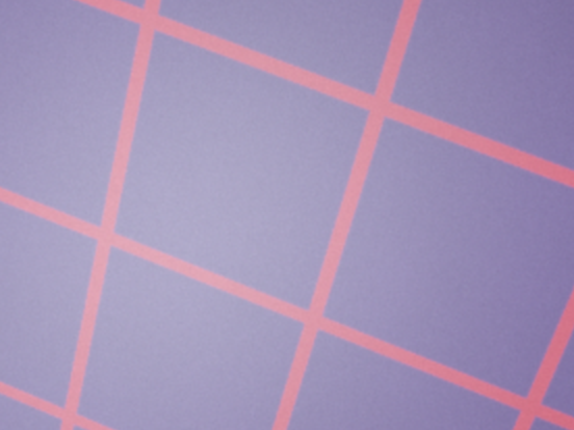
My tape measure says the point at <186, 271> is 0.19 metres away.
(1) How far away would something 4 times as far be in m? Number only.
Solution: 0.76
